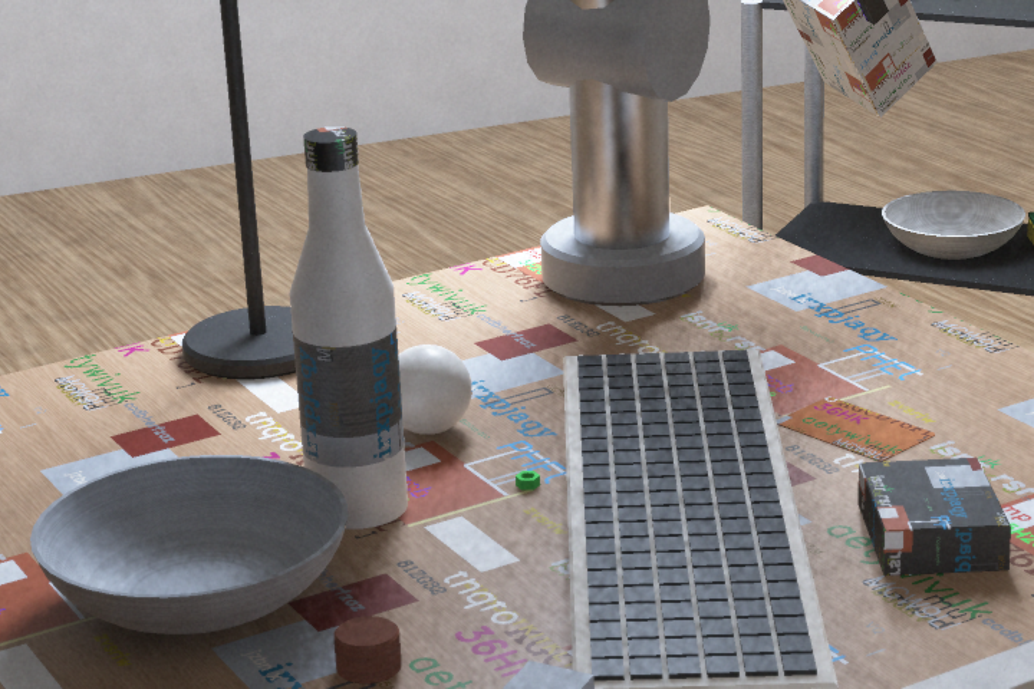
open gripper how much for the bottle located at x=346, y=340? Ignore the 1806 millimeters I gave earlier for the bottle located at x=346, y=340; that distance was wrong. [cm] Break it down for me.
Depth ≈ 134.0 cm
Edges: (293, 331), (395, 324)
Size in the image = √((395 − 293)² + (331 − 324)²) = 102 px
Focal length ≈ 2350 px
Real size = depth × size in the image / focal length = 134.0 × 102 / 2350 = 5.8 cm
